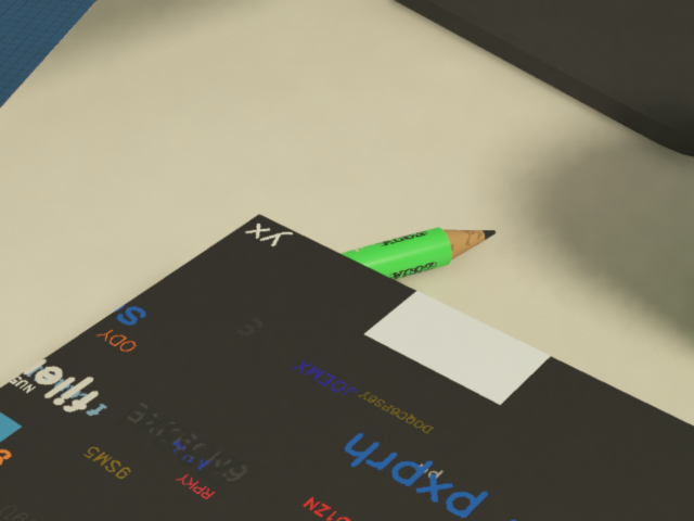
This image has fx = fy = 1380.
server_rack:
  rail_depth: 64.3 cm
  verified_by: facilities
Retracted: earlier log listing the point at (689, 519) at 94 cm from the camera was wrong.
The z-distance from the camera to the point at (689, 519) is 23.4 cm.
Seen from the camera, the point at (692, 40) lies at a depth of 42.4 cm.
